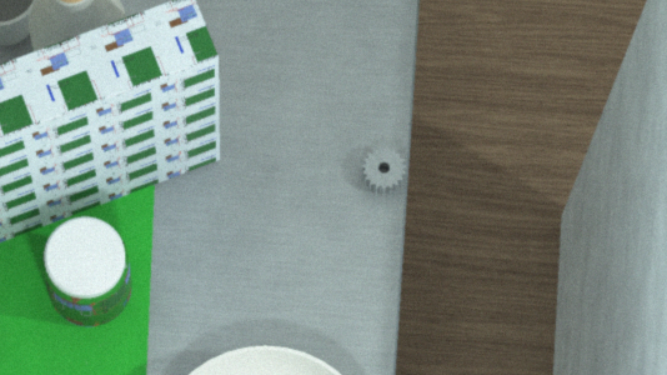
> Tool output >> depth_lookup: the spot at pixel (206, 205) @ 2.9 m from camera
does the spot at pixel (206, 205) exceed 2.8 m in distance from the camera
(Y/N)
Y.
